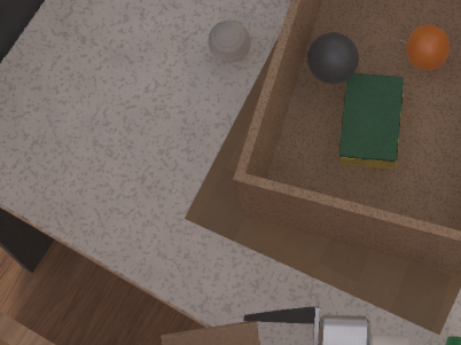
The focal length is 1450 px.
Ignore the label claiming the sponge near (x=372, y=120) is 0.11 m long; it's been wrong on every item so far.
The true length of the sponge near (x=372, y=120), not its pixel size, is 0.12 m.
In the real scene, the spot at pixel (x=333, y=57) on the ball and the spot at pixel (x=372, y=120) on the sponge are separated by 0.1 m, point to point.
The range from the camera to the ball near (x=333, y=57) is 1.83 m.
